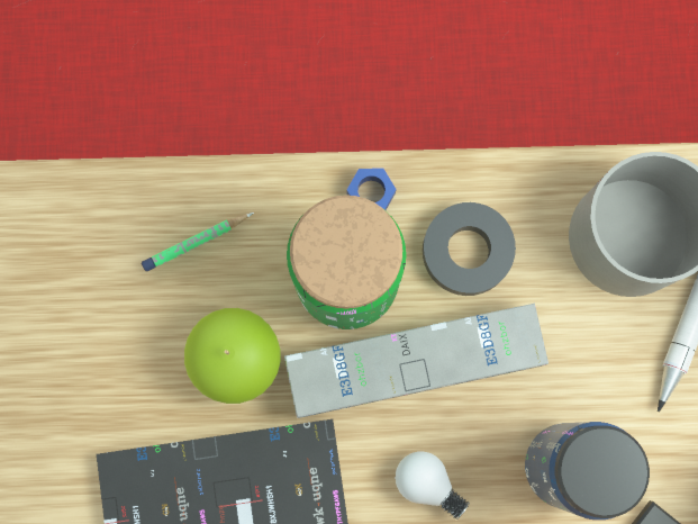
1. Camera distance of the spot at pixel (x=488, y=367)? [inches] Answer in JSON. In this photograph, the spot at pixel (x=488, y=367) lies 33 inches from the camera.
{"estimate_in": 33}
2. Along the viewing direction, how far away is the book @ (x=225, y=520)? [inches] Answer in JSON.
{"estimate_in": 33.4}
